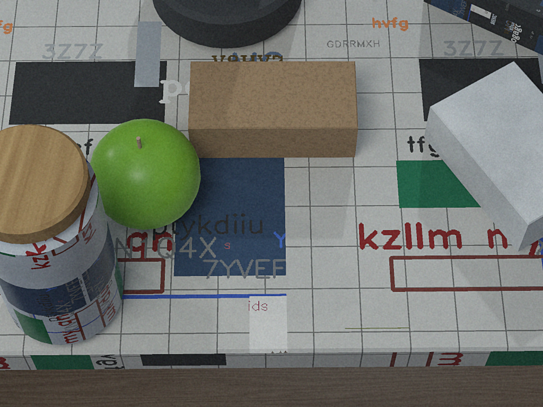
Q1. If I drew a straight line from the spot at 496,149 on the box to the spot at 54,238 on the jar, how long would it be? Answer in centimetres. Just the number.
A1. 29.3

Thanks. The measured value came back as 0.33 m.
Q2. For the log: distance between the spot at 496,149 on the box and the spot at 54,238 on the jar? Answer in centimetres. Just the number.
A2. 33

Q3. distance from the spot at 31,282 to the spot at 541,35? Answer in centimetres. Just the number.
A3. 44.3

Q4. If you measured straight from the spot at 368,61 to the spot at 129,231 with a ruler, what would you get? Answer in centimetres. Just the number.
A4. 23.4

